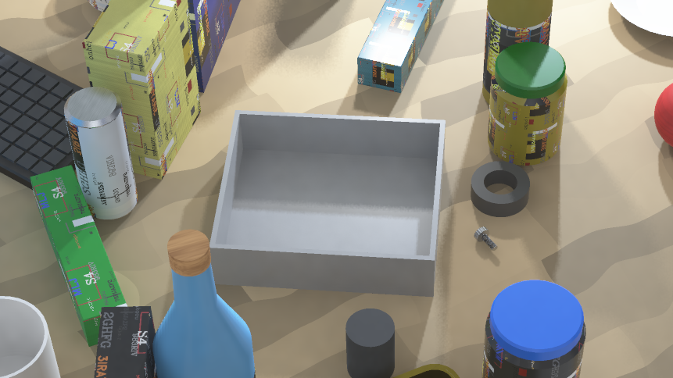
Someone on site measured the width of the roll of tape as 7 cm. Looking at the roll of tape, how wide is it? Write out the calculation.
Real size ≈ 7.0 cm (your figure)
Answer: 7.0 cm
